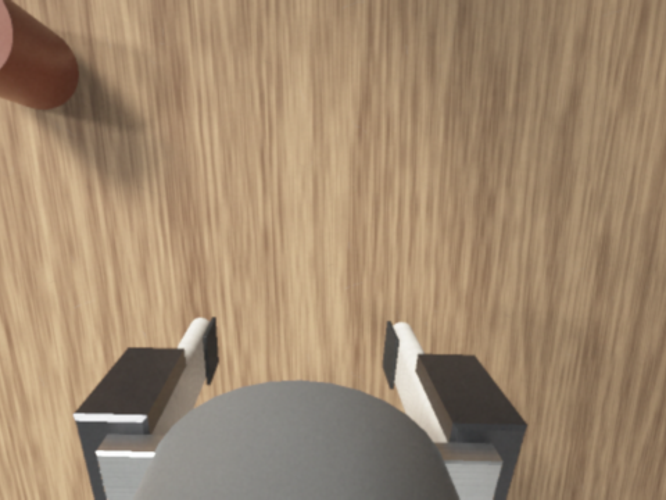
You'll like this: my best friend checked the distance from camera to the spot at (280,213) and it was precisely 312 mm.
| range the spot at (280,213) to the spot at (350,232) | 68 mm. |
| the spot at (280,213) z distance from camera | 312 mm. |
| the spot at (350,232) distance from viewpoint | 330 mm. |
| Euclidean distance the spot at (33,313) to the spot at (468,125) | 423 mm. |
